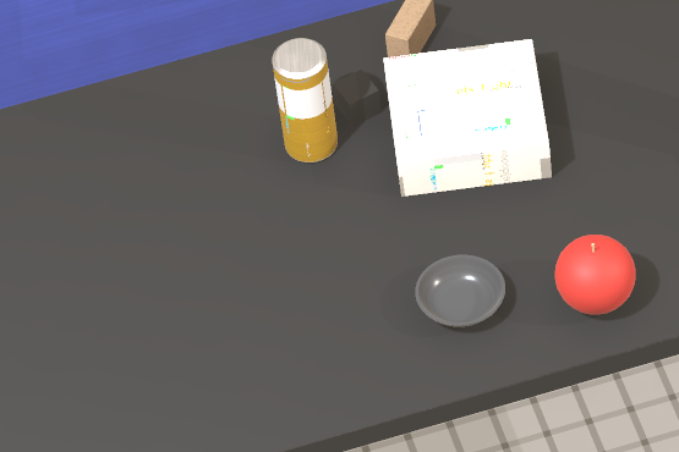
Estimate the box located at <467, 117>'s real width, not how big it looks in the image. 0.15 metres
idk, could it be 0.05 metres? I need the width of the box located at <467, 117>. 0.15 metres
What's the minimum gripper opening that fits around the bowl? 0.09 metres
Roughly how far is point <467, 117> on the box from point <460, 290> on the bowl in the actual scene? 0.18 metres
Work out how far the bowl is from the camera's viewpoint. 4.55 metres
